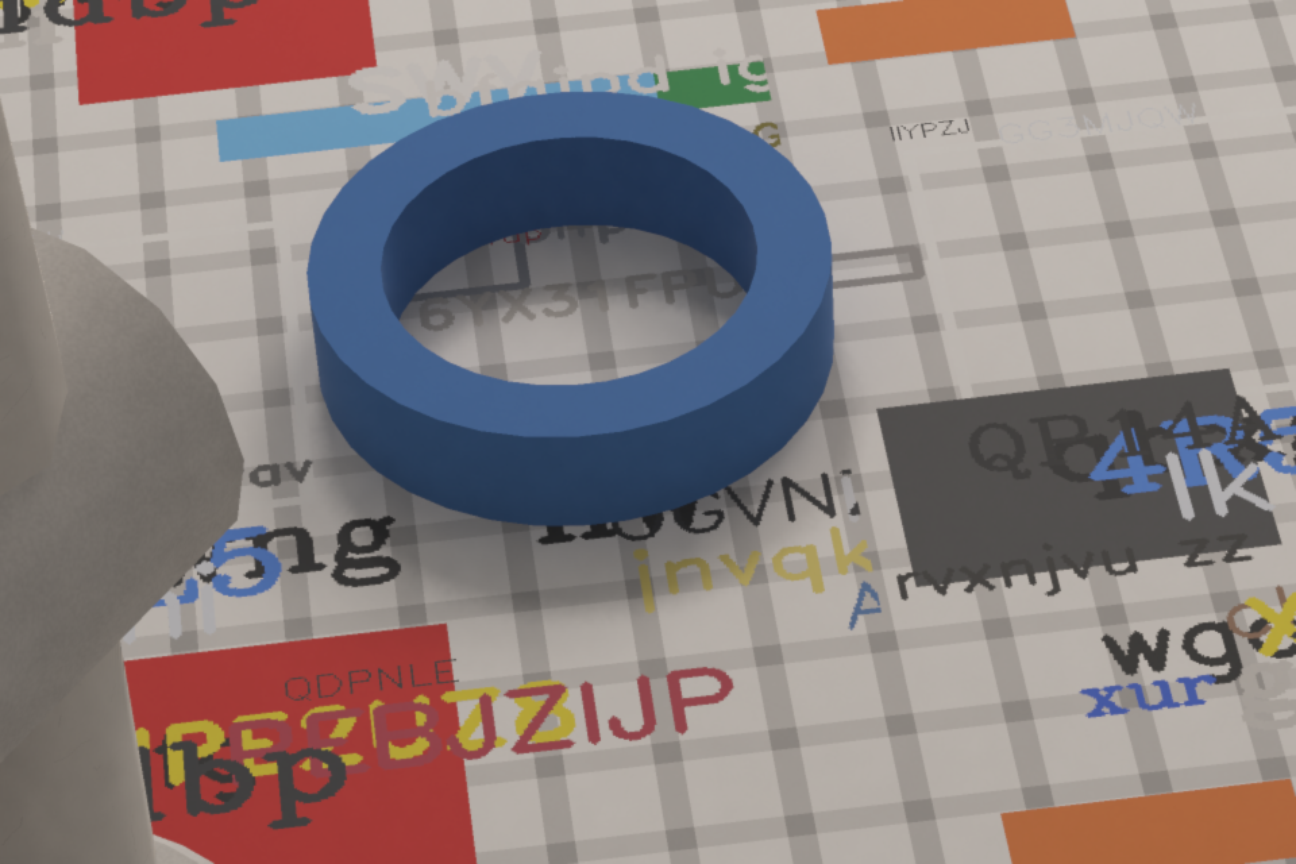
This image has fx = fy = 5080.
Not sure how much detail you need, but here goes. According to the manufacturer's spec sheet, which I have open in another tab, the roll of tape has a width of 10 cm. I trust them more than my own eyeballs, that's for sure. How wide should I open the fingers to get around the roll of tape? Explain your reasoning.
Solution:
Real span = 10.0 cm (as stated)
No estimate is needed, so the answer is 10.0 cm.
